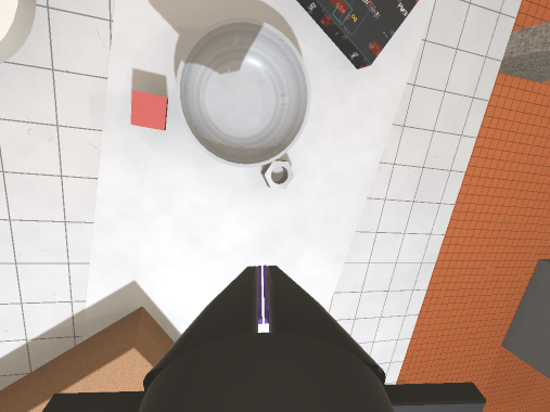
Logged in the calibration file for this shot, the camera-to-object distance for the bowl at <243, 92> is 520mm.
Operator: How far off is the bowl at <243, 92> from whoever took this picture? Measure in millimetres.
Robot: 520mm.
